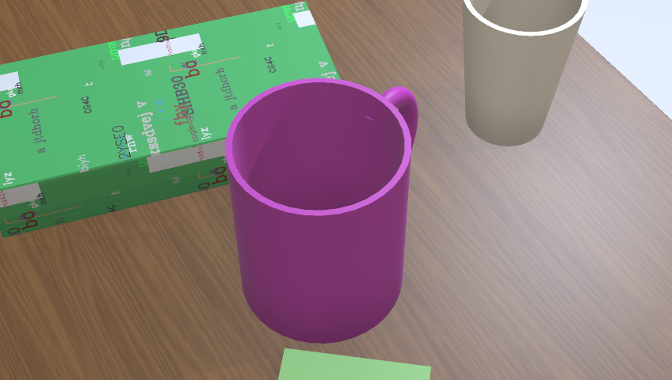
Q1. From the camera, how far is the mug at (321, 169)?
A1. 565 mm

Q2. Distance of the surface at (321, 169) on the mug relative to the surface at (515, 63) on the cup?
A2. 115 mm

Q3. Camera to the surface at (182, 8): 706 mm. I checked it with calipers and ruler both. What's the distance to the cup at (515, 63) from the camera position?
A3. 568 mm

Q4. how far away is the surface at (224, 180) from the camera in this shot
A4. 605 mm

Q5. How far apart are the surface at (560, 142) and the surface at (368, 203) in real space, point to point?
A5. 199 mm

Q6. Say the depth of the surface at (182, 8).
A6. 706 mm

